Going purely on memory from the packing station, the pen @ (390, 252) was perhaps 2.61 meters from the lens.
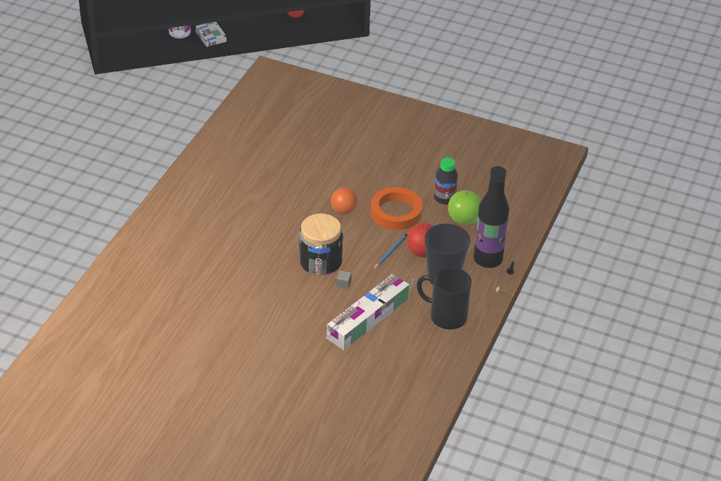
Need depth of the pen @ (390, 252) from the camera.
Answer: 3.14 meters.
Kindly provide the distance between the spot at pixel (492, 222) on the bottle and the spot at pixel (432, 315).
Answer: 0.22 meters.
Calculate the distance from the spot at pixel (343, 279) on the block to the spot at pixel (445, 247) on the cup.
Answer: 0.22 meters.
